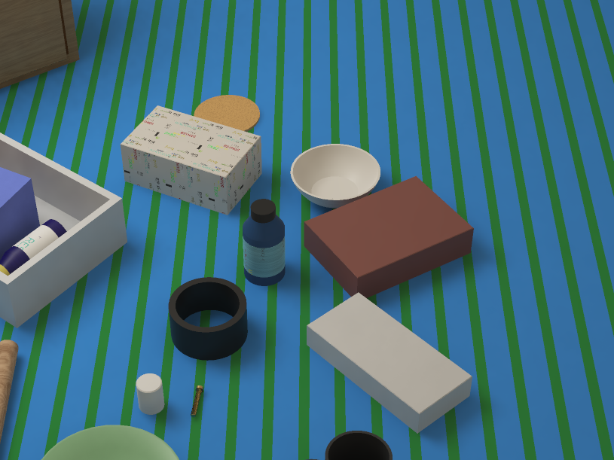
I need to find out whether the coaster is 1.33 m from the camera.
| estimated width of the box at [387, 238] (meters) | 0.18 |
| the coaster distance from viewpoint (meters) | 1.84 |
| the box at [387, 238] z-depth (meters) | 1.56 |
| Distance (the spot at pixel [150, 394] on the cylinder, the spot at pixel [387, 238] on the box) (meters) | 0.37 |
